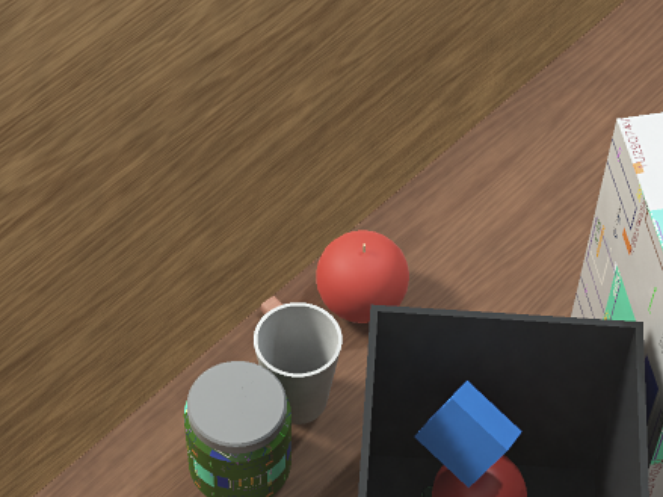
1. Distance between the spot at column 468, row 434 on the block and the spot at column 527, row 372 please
Measured point to point, the spot at column 468, row 434 on the block and the spot at column 527, row 372 are 0.09 metres apart.
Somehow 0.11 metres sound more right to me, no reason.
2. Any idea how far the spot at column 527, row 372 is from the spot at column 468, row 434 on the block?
Taking depth into account, the spot at column 468, row 434 on the block and the spot at column 527, row 372 are 0.09 metres apart.
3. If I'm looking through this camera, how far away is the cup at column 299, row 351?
The cup at column 299, row 351 is at a depth of 1.52 metres.
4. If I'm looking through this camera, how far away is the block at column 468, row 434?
The camera sees the block at column 468, row 434 at a depth of 1.31 metres.
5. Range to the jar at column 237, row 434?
Measured from the camera, the jar at column 237, row 434 is 1.39 metres away.
